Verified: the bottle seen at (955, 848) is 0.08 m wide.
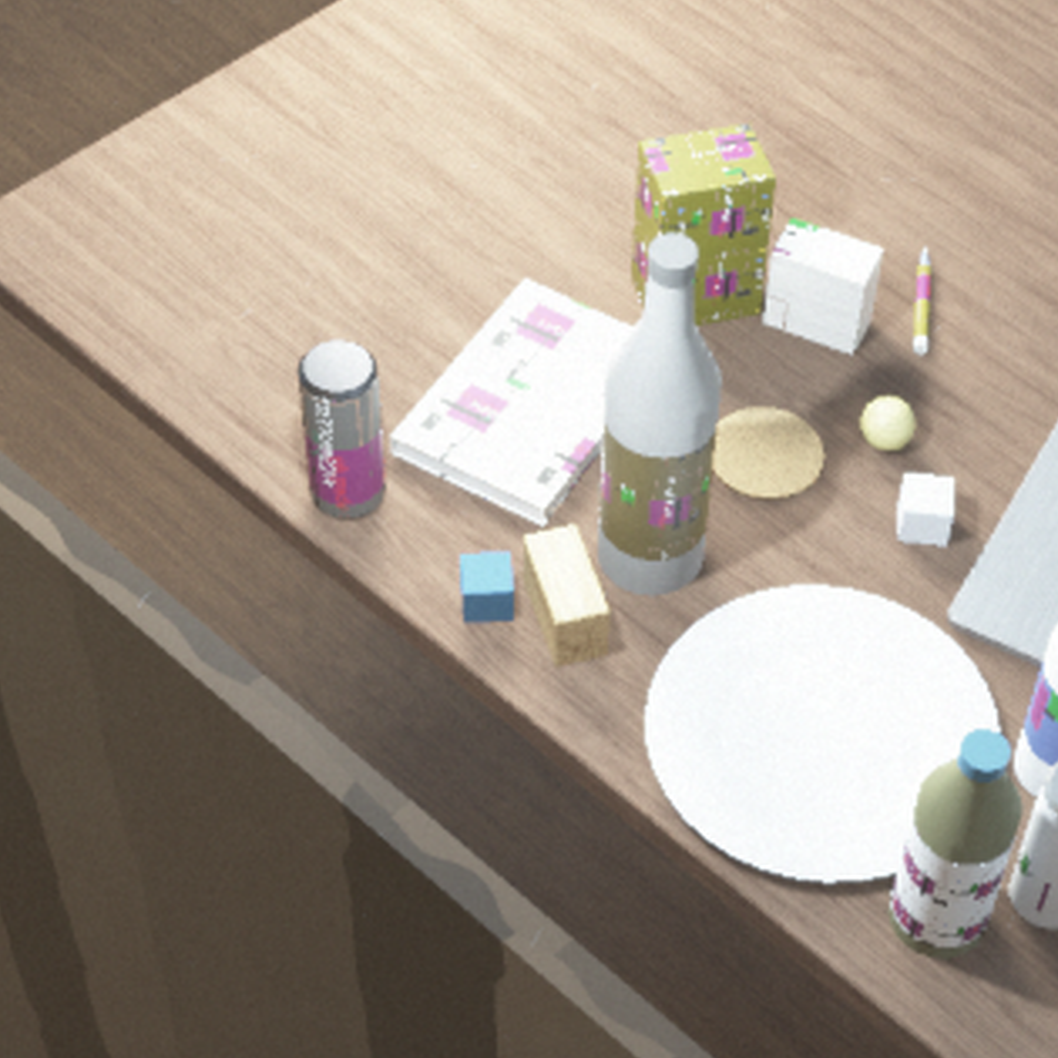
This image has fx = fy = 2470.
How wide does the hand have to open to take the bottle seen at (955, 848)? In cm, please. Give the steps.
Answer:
Physical size = 8.0 cm (your figure)
No estimate is needed, so the answer is 8.0 cm.
